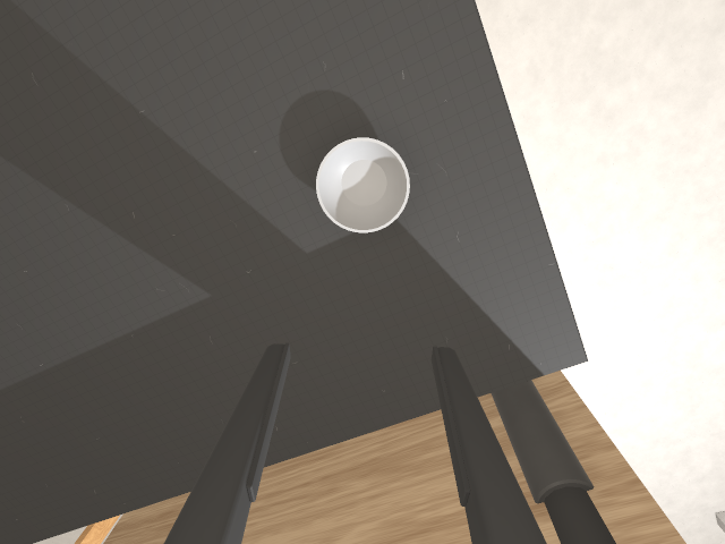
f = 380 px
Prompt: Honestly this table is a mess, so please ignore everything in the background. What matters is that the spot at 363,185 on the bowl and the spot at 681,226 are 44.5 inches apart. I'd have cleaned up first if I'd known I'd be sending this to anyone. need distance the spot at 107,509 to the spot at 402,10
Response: roughly 29 inches

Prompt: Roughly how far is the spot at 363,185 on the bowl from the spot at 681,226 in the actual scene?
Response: 44.5 inches

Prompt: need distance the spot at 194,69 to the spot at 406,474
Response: roughly 24.3 inches

